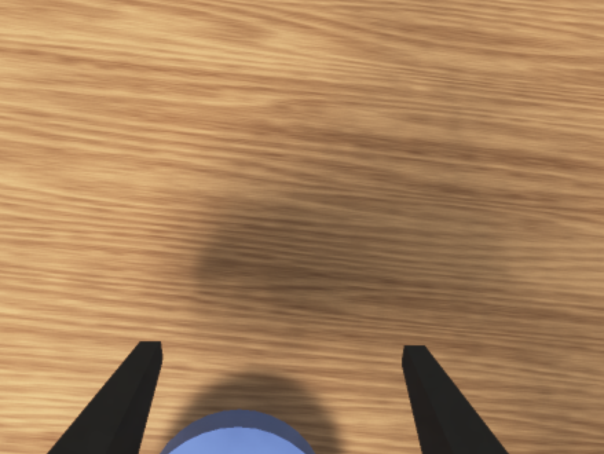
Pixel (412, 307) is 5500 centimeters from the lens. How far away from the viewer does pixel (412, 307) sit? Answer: Roughly 18.5 centimeters. The 5500 centimeters figure must have the wrong number or unit.
